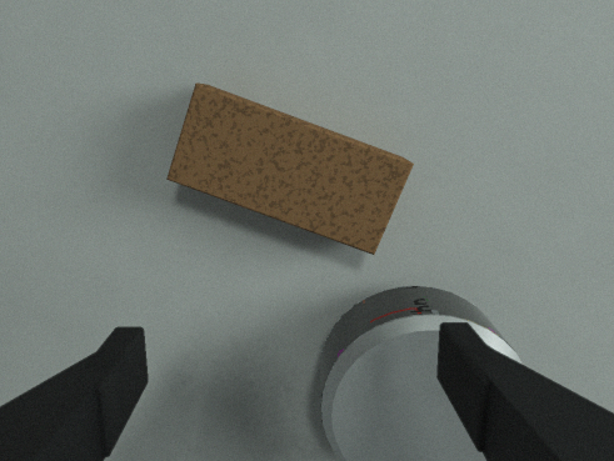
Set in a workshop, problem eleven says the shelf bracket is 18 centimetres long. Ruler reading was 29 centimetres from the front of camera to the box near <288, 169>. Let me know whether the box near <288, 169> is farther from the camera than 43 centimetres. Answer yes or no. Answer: no
